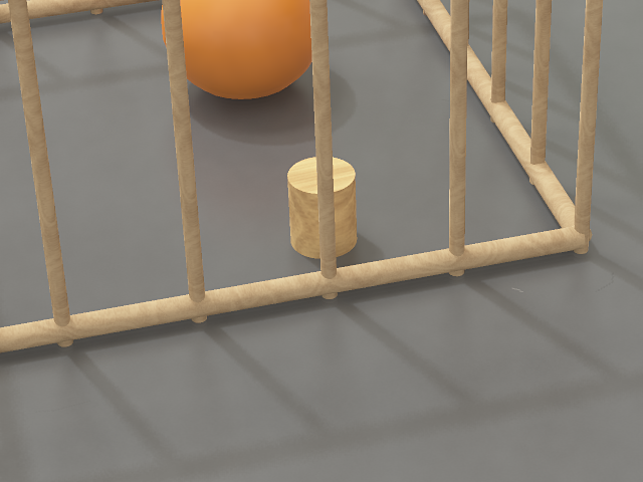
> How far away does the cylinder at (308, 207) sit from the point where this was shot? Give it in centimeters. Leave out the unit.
73.9
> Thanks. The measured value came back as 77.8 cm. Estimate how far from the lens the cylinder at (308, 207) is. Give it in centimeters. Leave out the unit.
77.8
